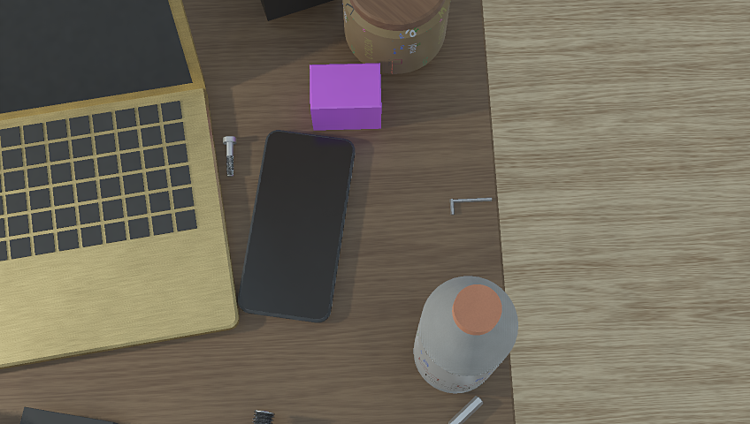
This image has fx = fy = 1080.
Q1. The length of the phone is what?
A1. Approximately 154 mm.

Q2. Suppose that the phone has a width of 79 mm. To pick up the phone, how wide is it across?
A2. That's given as 79 mm.

